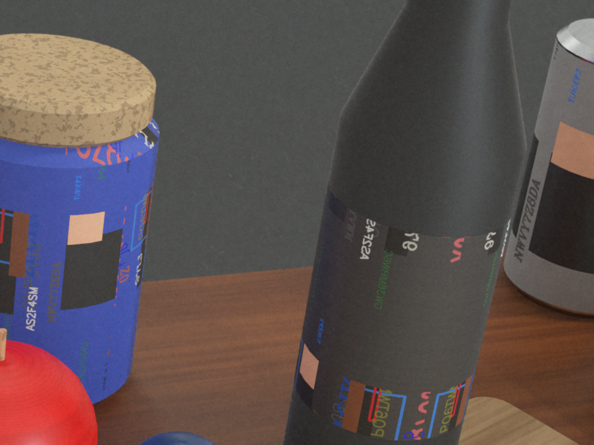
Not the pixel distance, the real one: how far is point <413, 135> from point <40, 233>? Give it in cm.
13.6cm.

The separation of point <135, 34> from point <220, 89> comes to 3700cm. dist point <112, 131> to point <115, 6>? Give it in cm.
247.8cm.

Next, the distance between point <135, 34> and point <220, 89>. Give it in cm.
About 27.7cm, going by the photo. Is 3700cm a typo?

